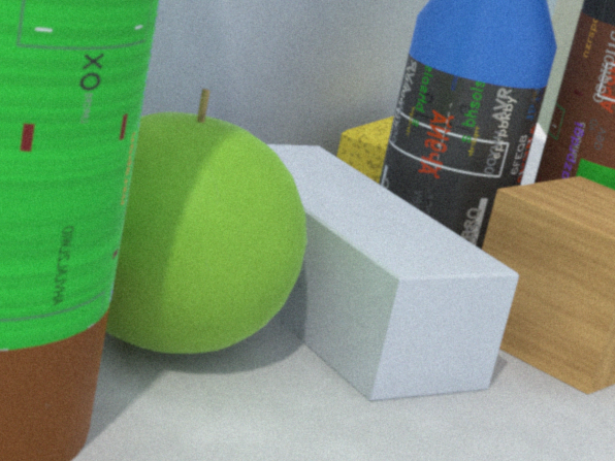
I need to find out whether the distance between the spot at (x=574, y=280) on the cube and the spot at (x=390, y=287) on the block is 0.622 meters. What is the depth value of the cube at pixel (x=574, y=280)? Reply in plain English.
The scene depth at the cube at pixel (x=574, y=280) is 0.45 meters.

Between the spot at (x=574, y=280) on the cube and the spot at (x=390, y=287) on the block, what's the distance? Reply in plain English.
The distance from the spot at (x=574, y=280) on the cube to the spot at (x=390, y=287) on the block is 0.082 meters.

